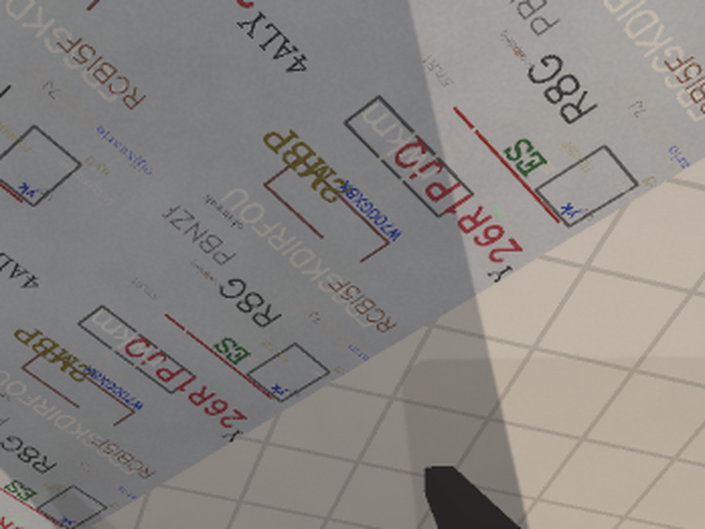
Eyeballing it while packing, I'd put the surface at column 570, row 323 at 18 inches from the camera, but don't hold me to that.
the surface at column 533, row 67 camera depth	6.8 inches
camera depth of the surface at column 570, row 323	8.3 inches
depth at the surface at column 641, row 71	6.9 inches
